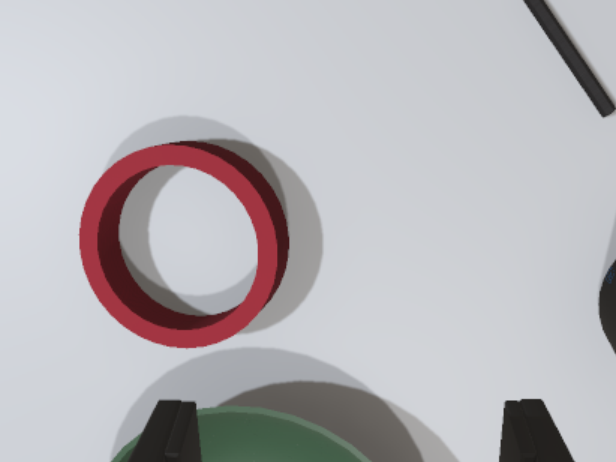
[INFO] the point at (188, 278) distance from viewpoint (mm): 393
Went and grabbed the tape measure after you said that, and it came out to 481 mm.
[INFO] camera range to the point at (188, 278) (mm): 481
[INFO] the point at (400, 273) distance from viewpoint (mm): 455
